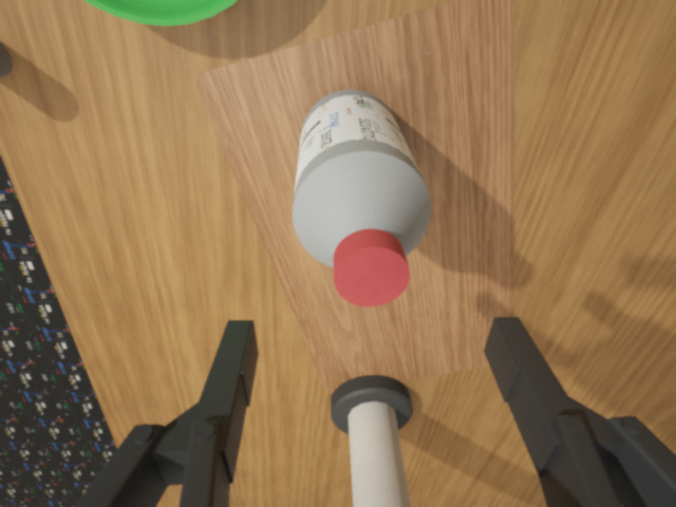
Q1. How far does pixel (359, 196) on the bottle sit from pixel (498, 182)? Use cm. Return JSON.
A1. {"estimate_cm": 18.1}

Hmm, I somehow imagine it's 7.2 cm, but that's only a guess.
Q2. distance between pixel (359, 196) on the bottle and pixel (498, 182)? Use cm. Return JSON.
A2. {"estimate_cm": 18.1}

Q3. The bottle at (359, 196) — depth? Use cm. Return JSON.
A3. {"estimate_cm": 17.3}

